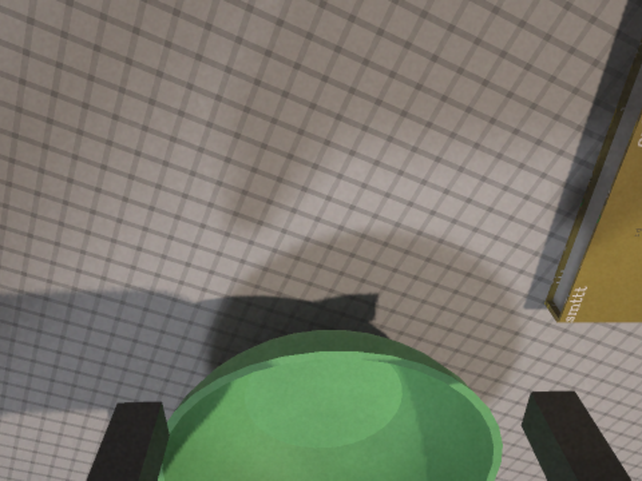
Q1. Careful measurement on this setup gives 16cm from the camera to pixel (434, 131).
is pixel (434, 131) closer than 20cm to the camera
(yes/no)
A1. yes

